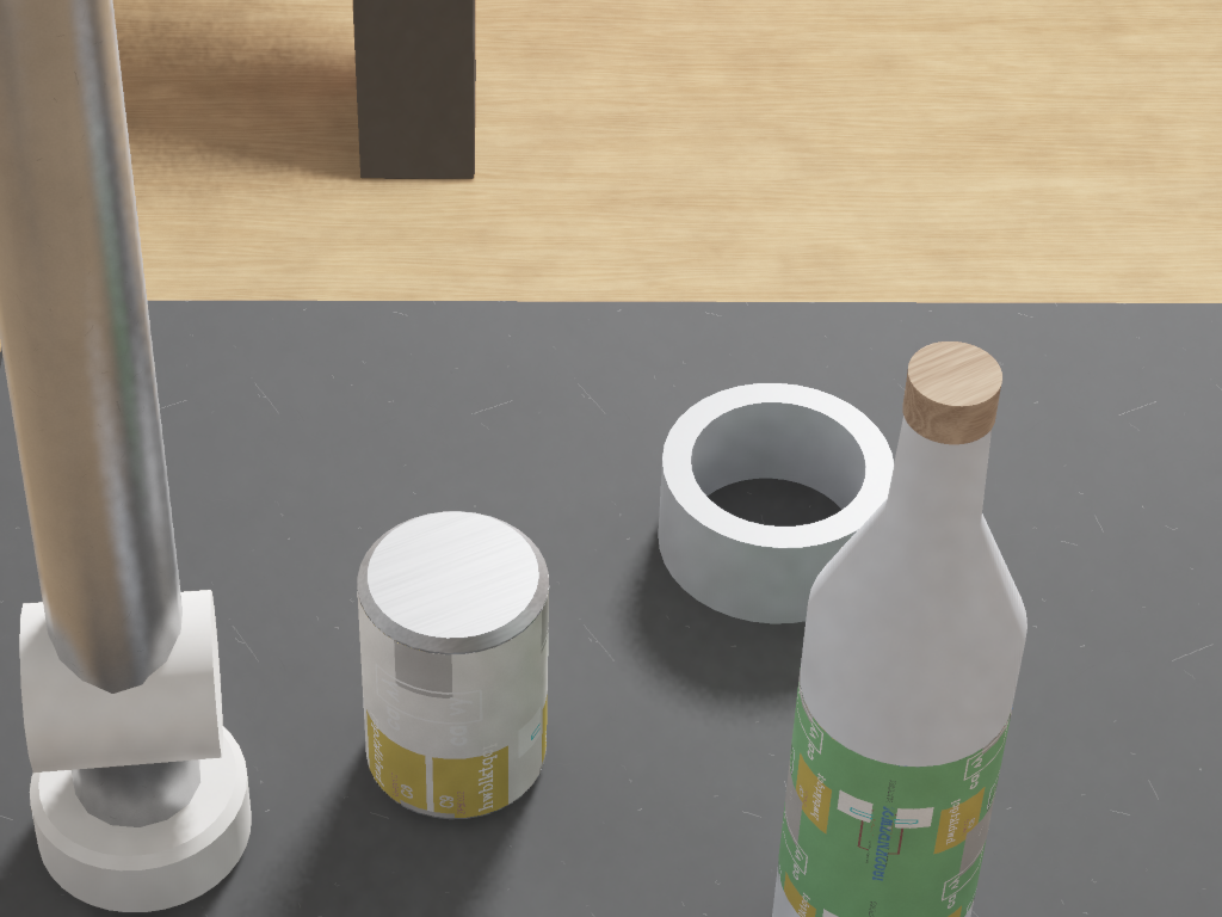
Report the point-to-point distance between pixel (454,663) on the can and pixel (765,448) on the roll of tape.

~0.252 m.

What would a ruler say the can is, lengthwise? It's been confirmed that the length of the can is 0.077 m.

0.077 m.

